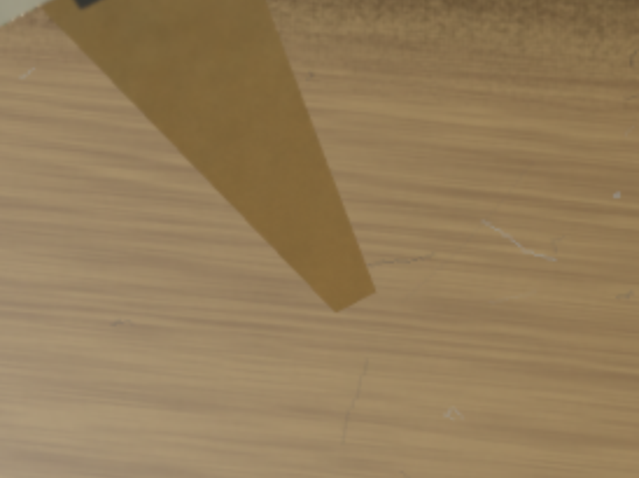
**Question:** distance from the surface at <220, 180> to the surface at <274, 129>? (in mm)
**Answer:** about 10 millimeters

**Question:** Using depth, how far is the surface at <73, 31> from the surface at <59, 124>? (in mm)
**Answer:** about 303 millimeters

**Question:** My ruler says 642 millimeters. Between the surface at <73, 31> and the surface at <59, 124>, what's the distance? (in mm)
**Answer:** 642 millimeters

